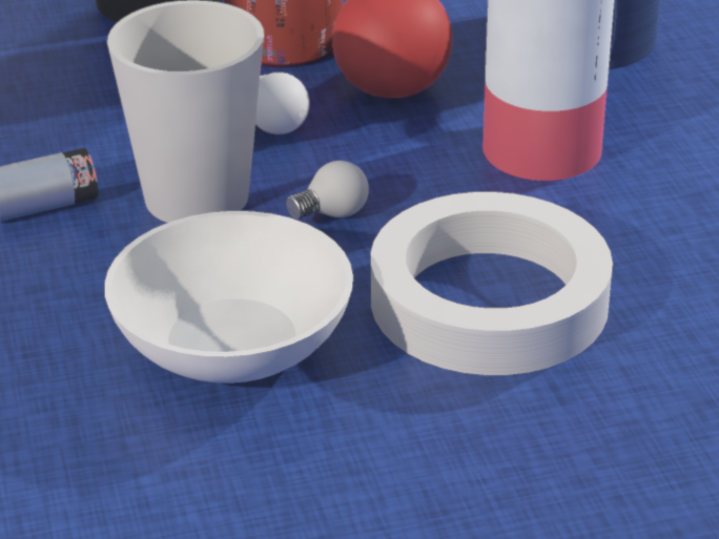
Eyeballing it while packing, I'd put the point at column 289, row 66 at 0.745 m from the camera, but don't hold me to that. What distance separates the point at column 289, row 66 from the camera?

1.005 m

